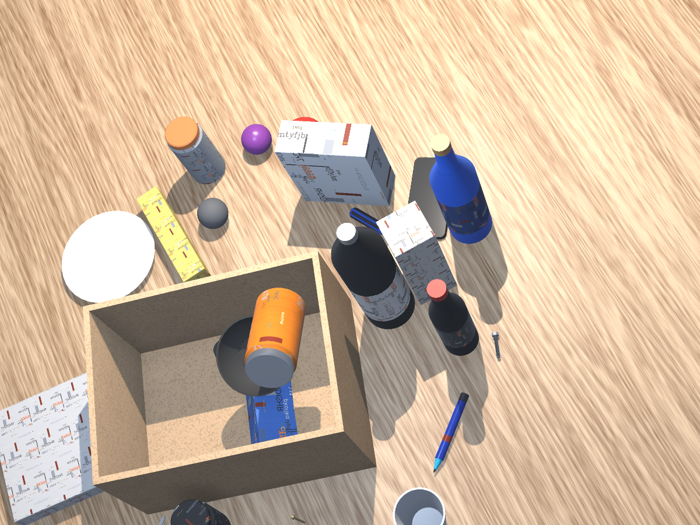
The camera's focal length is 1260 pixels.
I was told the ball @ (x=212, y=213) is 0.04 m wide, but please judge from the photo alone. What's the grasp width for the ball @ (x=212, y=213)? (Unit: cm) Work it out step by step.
Distance ≈ 227.0 cm
Edges: (201, 224), (223, 202)
Size in the image = √((223 − 201)² + (224 − 202)²) = 31 px
Physical size = distance × size in the image / focal length = 227.0 × 31 / 1260 = 5.6 cm
